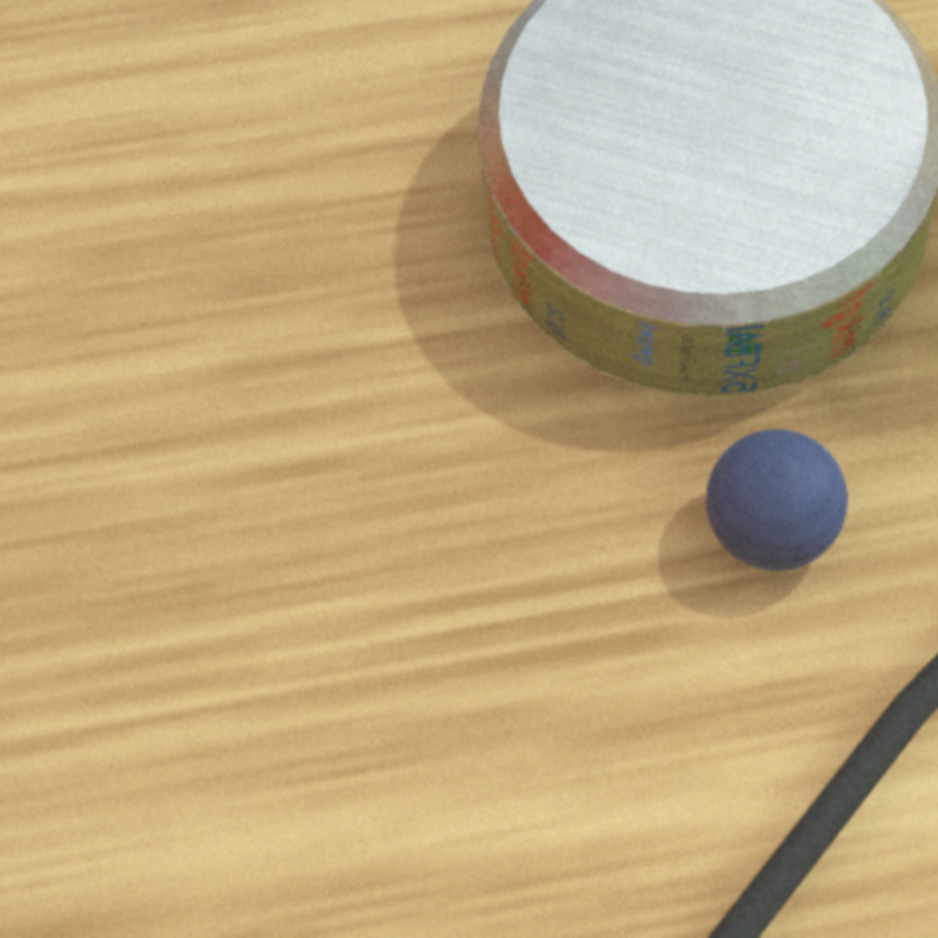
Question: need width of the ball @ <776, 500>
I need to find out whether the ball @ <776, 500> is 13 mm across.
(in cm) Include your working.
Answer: Distance ~ 40.4 cm
Opposite edges: (707, 500), (847, 500)
Apparent size = 847 - 707 = 140 px
Focal length ~ 2340 px
True size = distance * apparent size / focal length = 40.4 * 140 / 2340 = 2.4 cm
